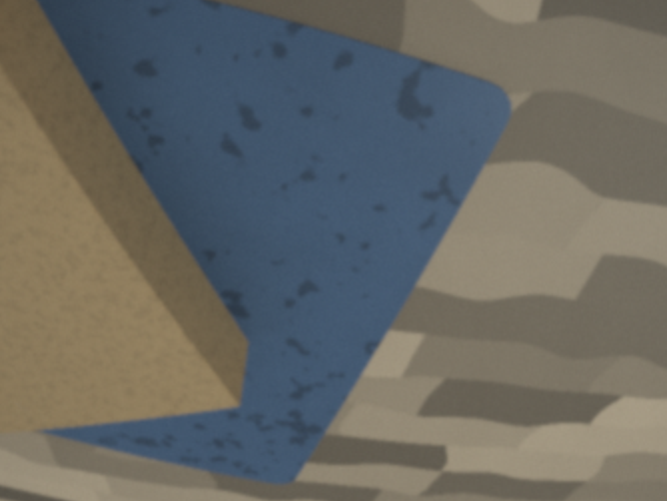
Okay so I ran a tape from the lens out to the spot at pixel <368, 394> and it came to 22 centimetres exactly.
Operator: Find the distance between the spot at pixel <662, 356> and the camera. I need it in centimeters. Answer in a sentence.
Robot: The camera sees the spot at pixel <662, 356> at a depth of 20.6 centimetres.
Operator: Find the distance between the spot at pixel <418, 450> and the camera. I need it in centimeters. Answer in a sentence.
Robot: The camera sees the spot at pixel <418, 450> at a depth of 24.6 centimetres.
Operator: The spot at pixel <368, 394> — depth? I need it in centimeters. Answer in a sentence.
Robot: The z-distance from the camera to the spot at pixel <368, 394> is 22 centimetres.
